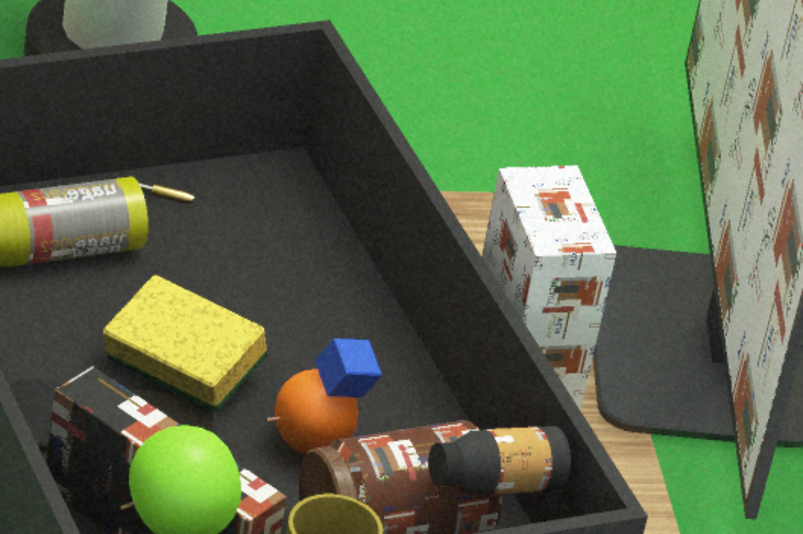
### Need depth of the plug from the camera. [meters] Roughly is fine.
3.1

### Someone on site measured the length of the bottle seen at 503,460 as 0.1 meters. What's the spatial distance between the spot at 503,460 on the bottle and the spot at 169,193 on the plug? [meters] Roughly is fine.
0.5

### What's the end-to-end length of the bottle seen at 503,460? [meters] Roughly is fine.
0.1

